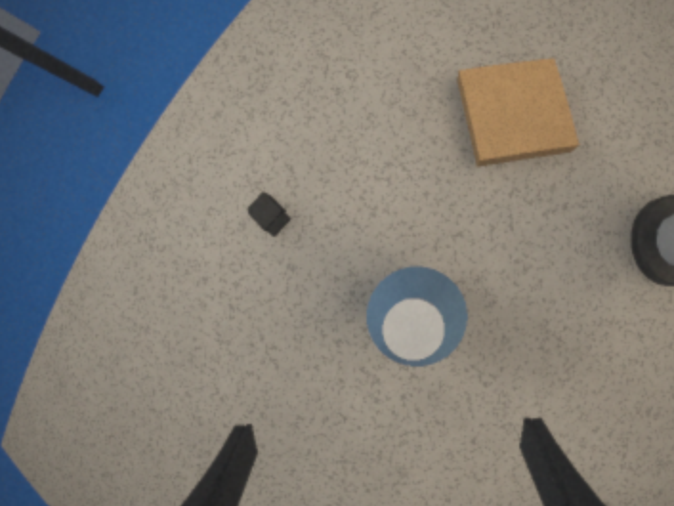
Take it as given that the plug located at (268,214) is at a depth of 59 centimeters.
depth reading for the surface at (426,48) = 57 centimeters
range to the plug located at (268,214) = 59 centimeters
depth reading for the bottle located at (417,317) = 29 centimeters
